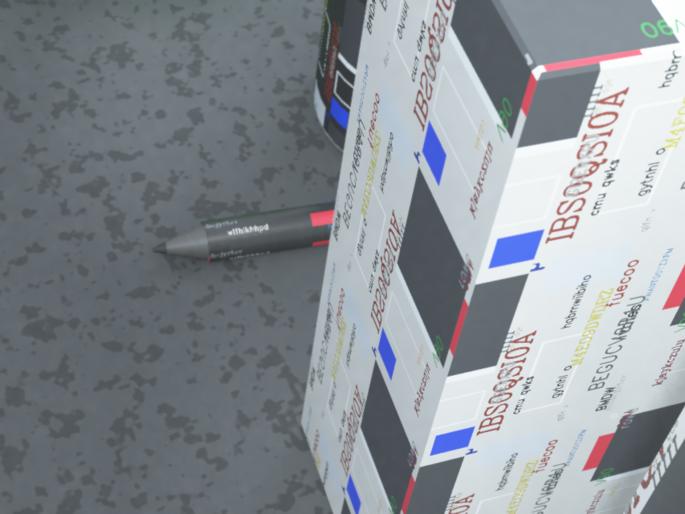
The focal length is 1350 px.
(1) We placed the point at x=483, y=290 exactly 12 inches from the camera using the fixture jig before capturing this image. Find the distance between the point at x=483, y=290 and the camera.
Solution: It's 12 inches.
